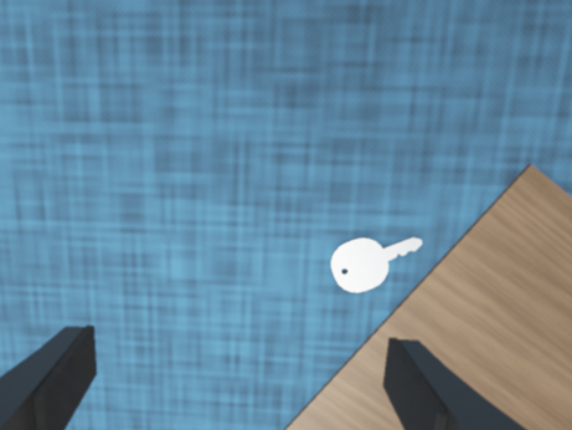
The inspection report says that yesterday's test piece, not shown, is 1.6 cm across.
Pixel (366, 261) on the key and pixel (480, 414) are 13 cm apart.
